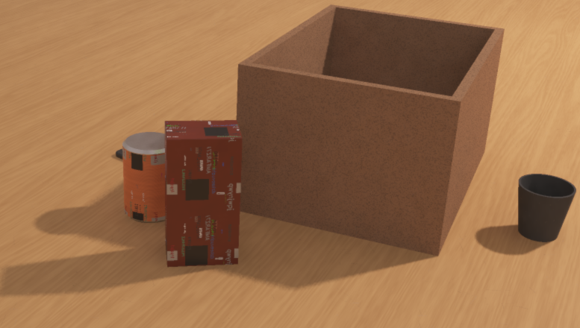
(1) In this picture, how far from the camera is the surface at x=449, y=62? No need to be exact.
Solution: 143 centimetres.
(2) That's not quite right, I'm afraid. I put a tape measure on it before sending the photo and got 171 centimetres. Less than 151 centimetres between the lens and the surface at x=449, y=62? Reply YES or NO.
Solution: NO.
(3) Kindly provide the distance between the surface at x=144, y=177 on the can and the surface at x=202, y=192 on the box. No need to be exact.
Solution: 17 centimetres.
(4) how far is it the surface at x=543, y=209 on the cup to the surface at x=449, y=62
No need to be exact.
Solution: 44 centimetres.
